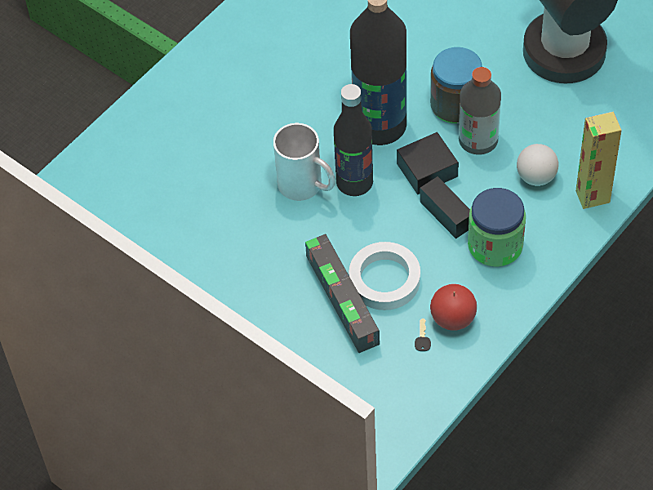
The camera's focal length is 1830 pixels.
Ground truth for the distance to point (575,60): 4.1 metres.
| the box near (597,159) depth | 3.8 metres |
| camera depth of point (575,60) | 4.1 metres |
